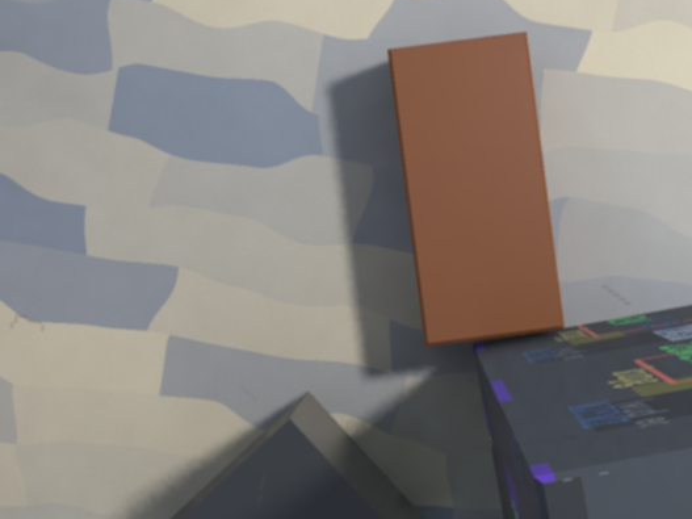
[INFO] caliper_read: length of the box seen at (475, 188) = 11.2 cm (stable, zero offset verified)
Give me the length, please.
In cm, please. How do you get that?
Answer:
Real size ≈ 11.2 cm (given)
So the length is 11.2 cm.
